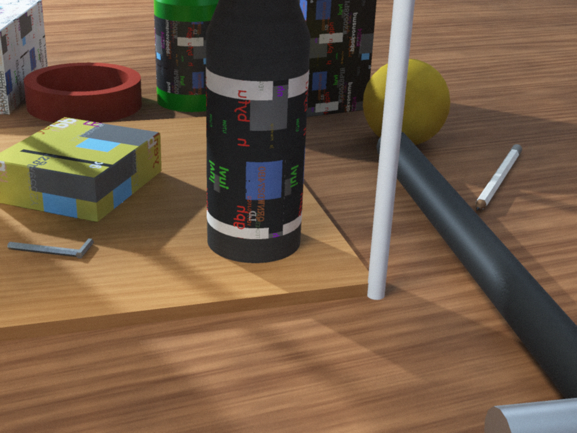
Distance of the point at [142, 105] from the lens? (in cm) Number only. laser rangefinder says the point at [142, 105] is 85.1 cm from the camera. 85.1
